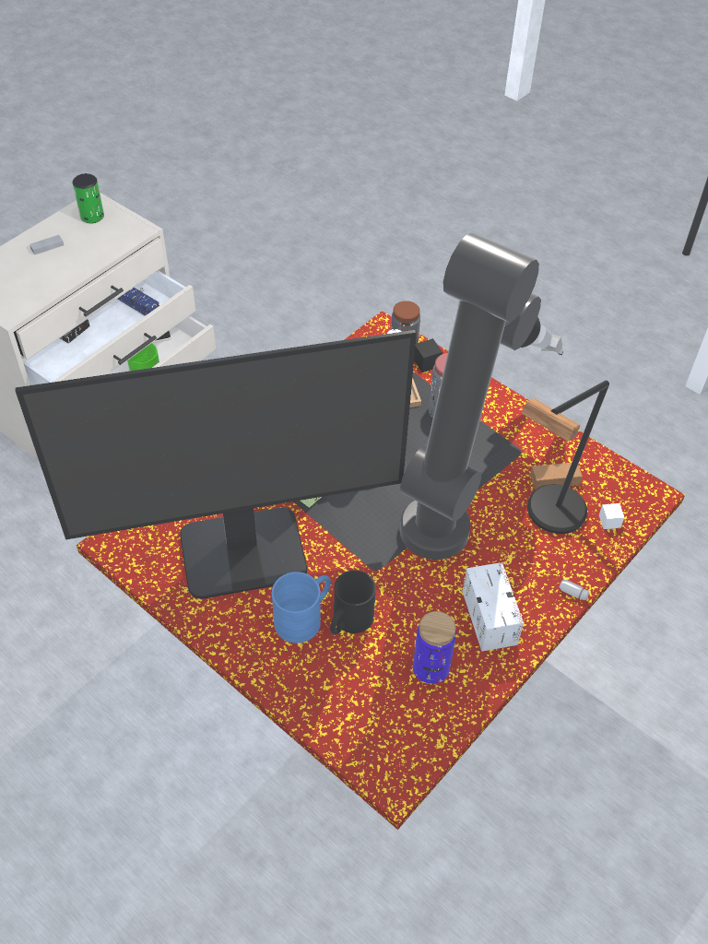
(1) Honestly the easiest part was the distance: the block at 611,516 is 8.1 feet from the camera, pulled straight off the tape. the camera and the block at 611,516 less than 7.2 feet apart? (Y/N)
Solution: N
